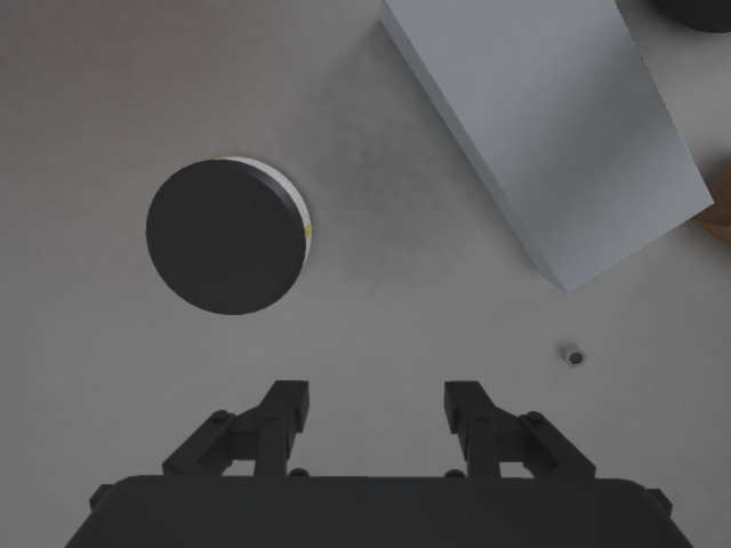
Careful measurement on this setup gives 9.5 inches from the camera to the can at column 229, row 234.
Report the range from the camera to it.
9.5 inches.

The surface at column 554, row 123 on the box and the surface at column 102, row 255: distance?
Approx. 10.5 inches.

